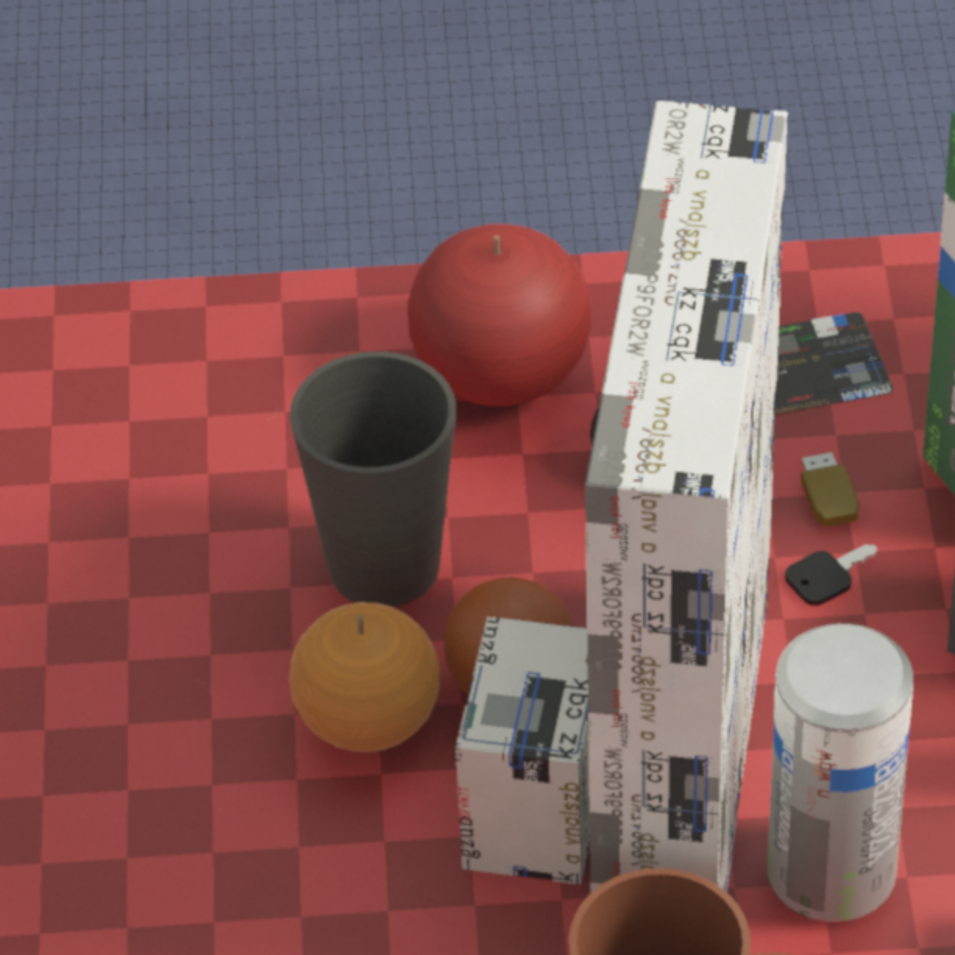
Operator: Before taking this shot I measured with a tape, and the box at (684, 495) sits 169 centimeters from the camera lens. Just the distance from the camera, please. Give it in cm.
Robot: 169 centimeters
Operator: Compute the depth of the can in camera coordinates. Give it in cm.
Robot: 188 centimeters
